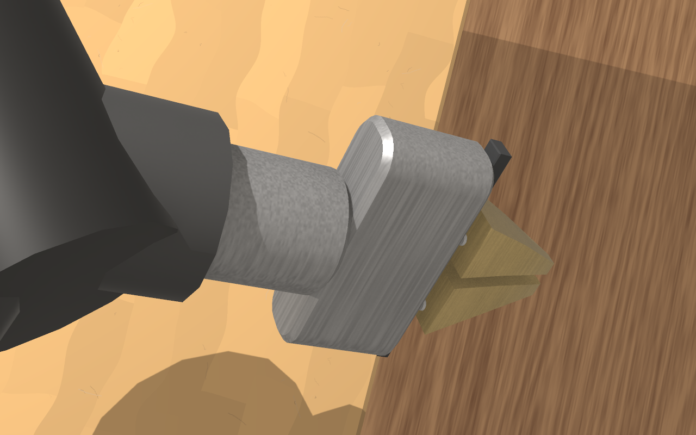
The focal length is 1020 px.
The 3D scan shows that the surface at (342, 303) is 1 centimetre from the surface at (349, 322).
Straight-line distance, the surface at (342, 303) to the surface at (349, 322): 1 centimetre.
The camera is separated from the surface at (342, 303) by 34.5 centimetres.
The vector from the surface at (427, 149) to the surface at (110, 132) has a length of 10.1 centimetres.
